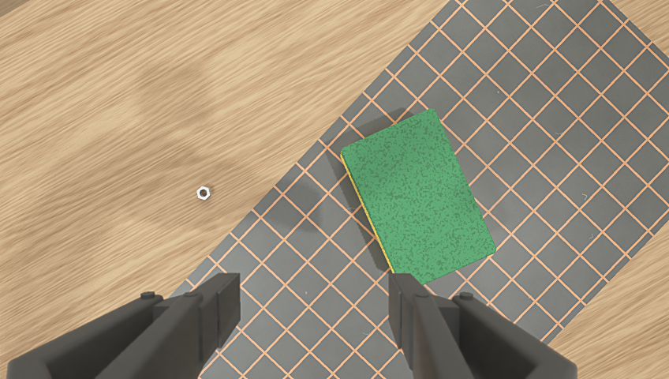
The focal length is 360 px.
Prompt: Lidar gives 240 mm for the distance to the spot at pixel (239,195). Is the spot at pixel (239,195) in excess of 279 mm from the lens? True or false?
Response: False.

